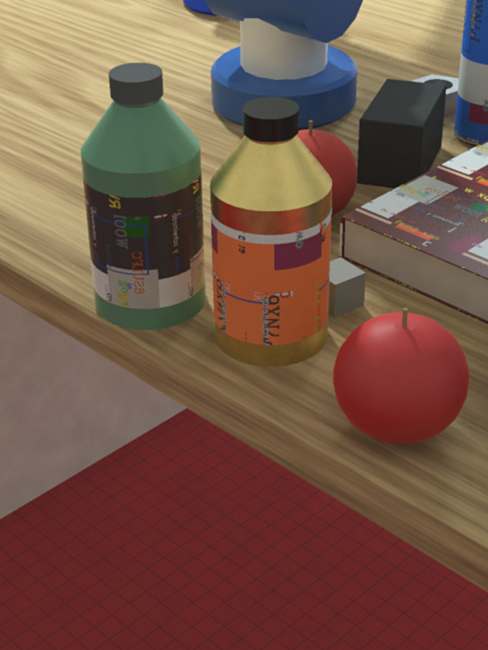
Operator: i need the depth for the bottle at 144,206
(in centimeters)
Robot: 67.4
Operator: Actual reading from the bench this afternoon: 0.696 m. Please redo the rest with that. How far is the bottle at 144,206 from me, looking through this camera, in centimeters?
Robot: 69.6
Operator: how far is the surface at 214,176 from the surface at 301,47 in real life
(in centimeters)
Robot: 33.5
